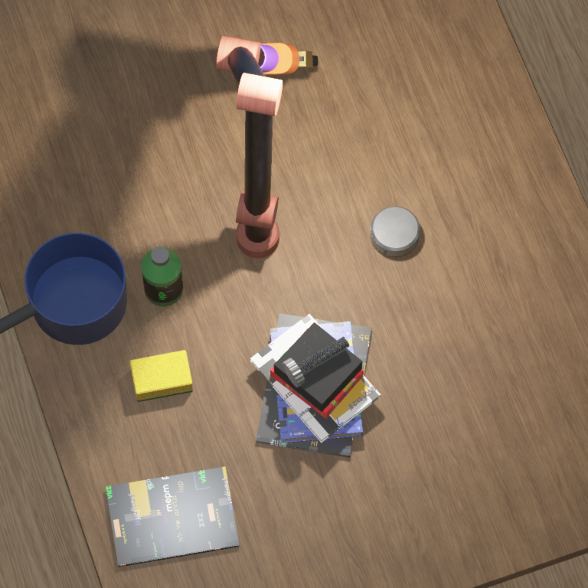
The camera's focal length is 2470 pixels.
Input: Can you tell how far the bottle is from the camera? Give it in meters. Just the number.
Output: 4.14
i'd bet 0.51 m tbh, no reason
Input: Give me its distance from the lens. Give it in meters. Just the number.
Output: 4.14
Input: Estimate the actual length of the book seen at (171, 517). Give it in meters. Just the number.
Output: 0.2
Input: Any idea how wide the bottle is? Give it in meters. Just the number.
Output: 0.07
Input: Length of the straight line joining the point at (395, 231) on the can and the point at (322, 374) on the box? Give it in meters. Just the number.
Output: 0.33
